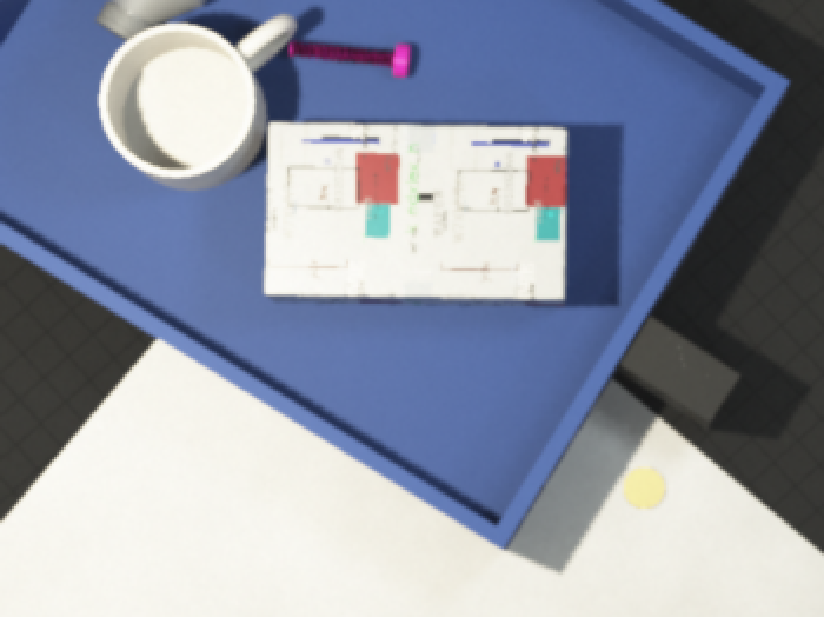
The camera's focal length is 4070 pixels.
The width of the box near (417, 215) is 0.1 meters.
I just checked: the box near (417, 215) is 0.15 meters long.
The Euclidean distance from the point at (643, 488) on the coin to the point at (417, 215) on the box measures 0.19 meters.
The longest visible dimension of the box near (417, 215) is 0.15 meters.
